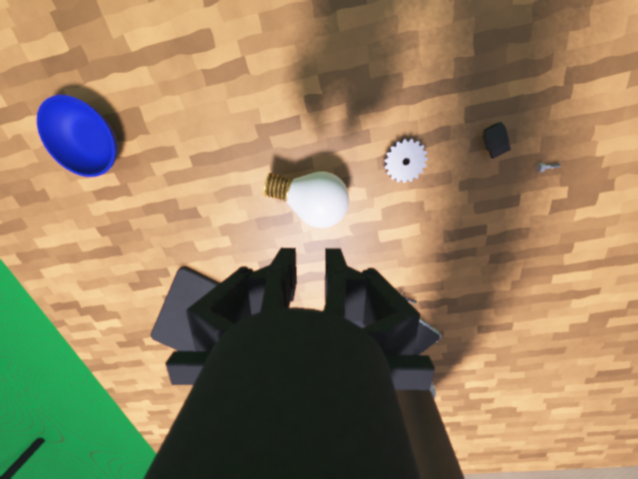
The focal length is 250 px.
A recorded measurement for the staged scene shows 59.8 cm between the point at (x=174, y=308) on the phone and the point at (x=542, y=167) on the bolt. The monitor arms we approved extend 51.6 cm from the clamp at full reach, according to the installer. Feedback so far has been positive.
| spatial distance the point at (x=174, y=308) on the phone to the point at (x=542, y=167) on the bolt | 59.8 cm |
